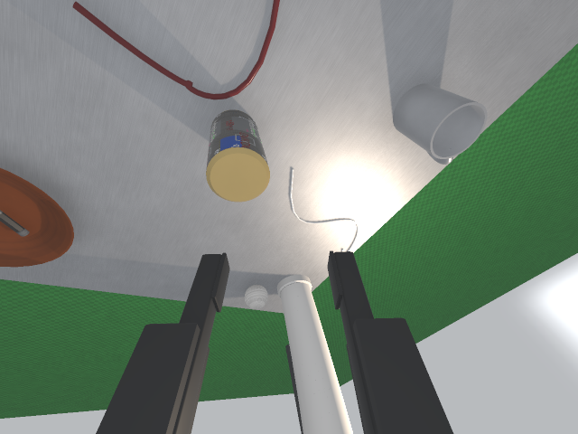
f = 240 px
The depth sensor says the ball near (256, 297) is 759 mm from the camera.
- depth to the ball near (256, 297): 759 mm
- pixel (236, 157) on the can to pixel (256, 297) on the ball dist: 555 mm
